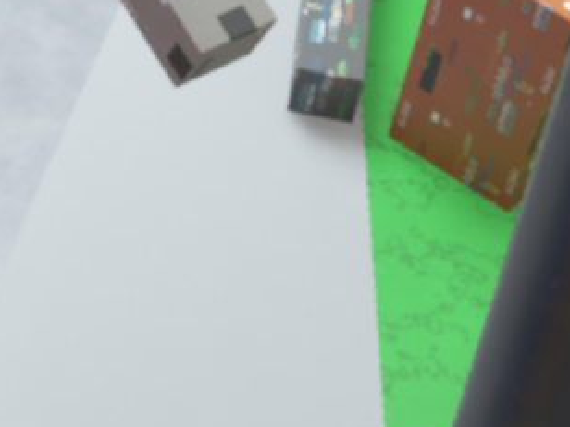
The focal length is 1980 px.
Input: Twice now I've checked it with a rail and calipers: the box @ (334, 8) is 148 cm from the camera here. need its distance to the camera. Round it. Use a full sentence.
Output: The box @ (334, 8) sits 148 cm from the camera.
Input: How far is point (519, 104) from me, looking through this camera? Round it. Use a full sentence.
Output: The depth of point (519, 104) is 136 cm.
